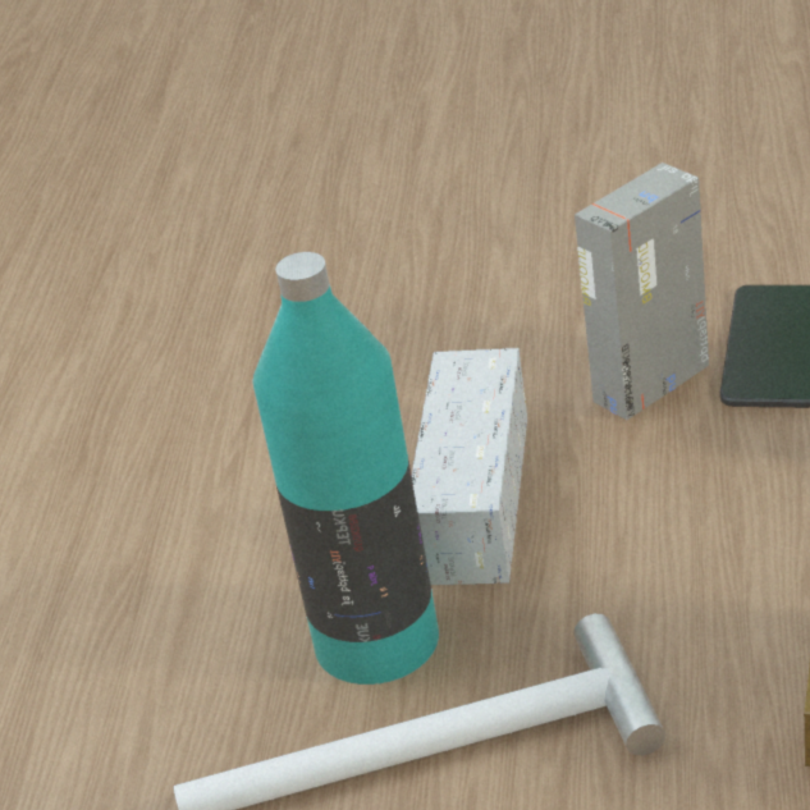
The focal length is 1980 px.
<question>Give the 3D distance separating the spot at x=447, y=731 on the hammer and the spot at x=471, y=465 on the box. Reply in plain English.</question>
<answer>roughly 0.22 m</answer>
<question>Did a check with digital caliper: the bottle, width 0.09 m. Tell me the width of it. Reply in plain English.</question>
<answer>0.09 m, going by the figure you gave.</answer>
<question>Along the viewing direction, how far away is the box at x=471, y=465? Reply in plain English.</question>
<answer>The depth is 1.47 m.</answer>
